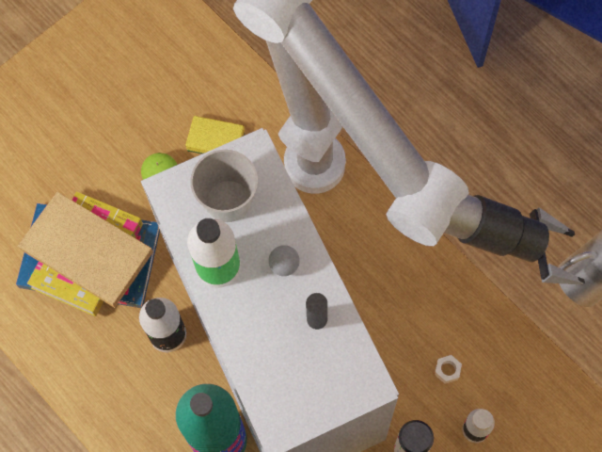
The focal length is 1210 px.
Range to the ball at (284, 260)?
1.63 m
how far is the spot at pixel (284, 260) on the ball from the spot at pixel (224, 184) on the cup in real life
0.16 m
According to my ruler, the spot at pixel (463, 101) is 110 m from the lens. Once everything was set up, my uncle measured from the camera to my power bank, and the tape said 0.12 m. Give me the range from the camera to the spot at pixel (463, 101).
That 110 m doesn't fit this picture. I'd estimate 2.8 m.
